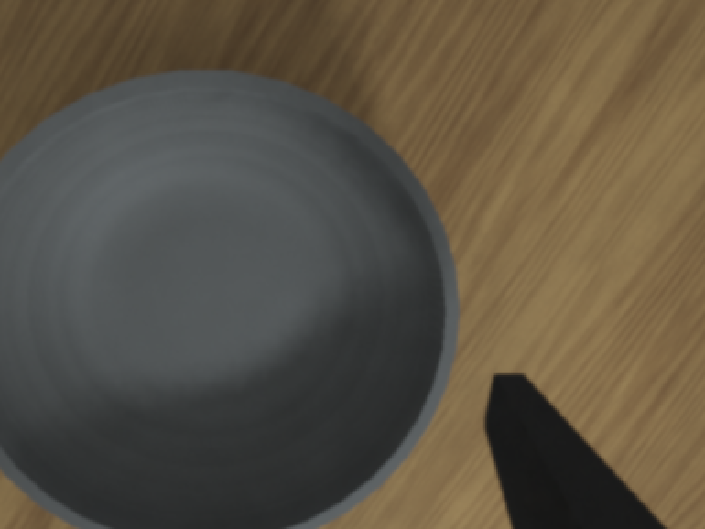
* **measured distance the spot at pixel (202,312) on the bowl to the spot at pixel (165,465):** 37 mm.
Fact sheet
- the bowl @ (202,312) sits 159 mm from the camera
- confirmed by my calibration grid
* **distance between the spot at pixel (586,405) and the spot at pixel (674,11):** 105 mm.
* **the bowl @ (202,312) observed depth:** 159 mm.
